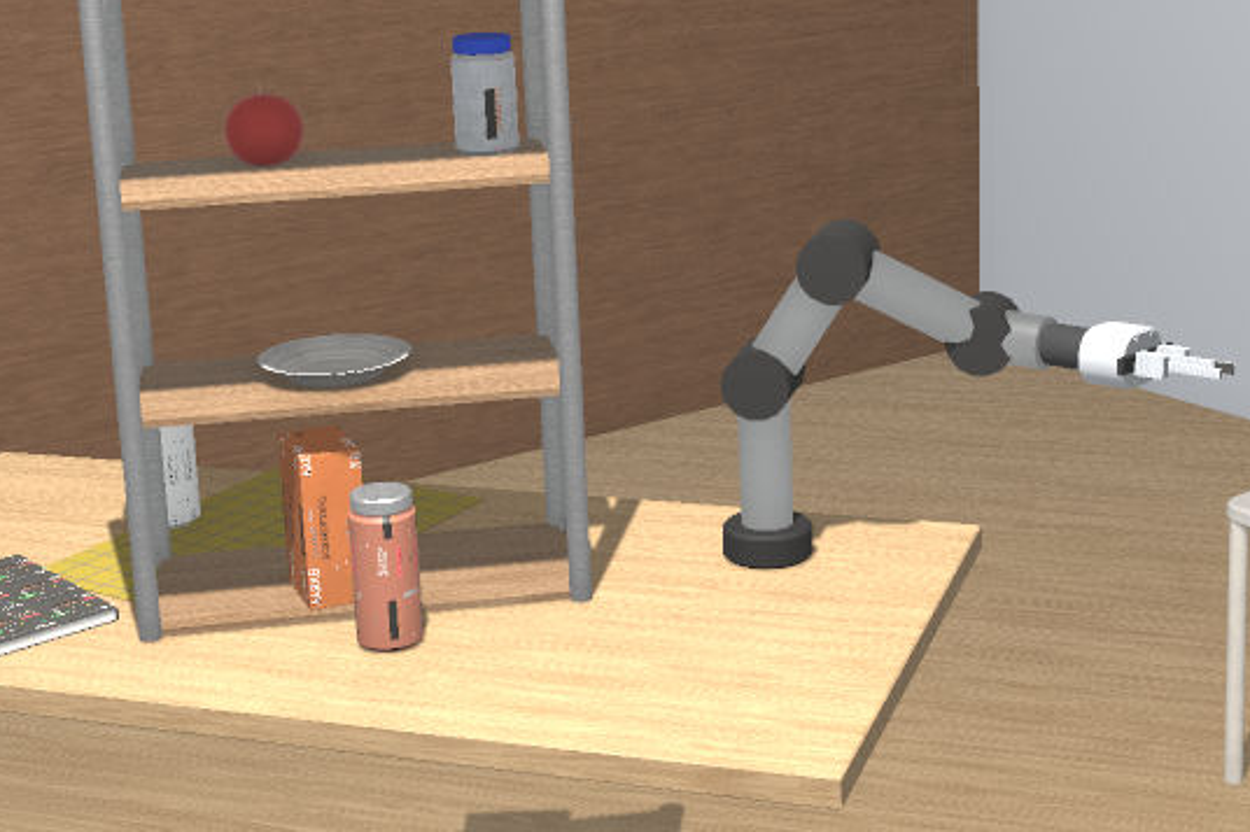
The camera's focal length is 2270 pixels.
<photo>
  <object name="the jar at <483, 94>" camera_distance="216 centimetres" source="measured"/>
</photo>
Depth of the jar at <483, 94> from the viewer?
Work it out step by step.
Distance ≈ 216.0 cm (from the question)
There's nothing to calculate: the depth is 216.0 cm.
